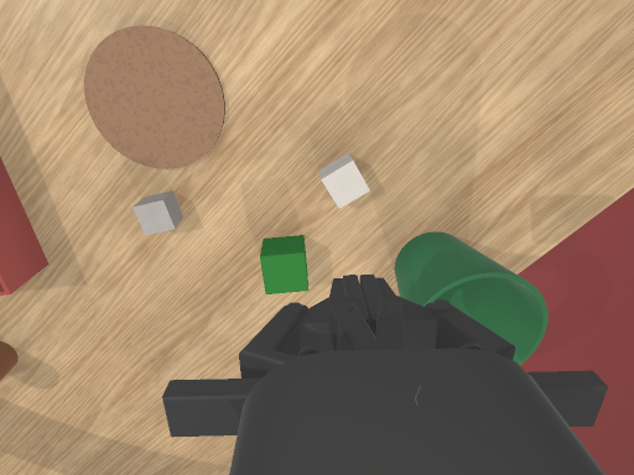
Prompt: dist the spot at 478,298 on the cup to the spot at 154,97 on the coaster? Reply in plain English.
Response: My estimate is 27.1cm.

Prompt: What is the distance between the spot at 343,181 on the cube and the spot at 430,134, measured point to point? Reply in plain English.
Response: About 7.3cm.

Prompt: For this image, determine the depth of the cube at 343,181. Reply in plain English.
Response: That's 24.9cm.

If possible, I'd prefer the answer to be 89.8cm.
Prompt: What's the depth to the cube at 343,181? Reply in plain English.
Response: Depth: 24.9cm.

